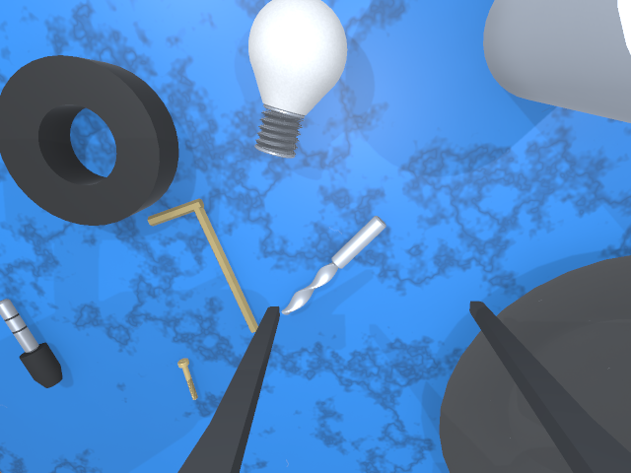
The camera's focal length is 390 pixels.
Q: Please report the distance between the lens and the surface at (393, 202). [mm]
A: 177 millimetres
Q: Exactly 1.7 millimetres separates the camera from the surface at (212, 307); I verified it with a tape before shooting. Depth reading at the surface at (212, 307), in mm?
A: About 202 millimetres, going by the photo. Is 1.7 millimetres a typo?
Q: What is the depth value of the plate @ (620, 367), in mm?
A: 189 millimetres
